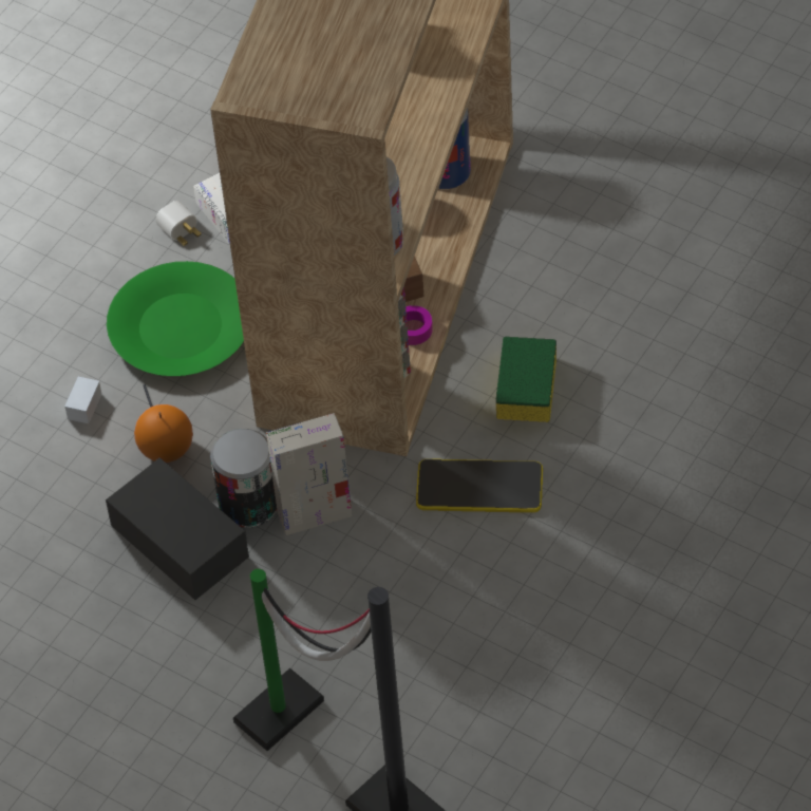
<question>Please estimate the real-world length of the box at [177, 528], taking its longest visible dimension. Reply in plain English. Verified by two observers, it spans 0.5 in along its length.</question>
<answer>0.5 in can't be right. It looks like about 0.5 feet.</answer>
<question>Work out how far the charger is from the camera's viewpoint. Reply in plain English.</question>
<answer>Somewhere near 13.1 feet.</answer>
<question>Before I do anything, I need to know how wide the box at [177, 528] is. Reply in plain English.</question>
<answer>Looks like 0.3 feet.</answer>
